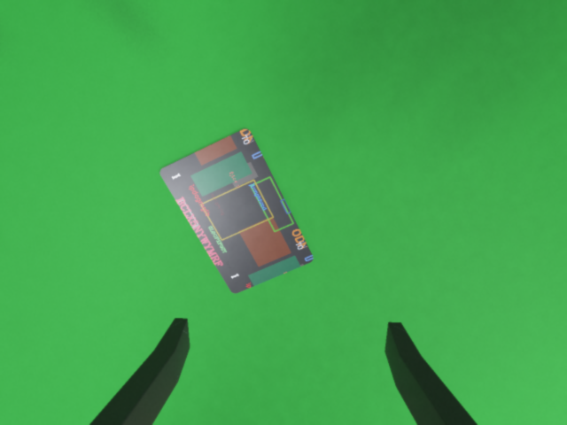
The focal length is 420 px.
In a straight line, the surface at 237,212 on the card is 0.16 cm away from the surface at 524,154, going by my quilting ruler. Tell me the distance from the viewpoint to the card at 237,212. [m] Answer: 0.232 m
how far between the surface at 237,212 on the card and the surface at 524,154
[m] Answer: That 0.16 cm doesn't fit this picture. I'd estimate 0.158 m.
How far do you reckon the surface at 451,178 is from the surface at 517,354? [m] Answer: 0.135 m
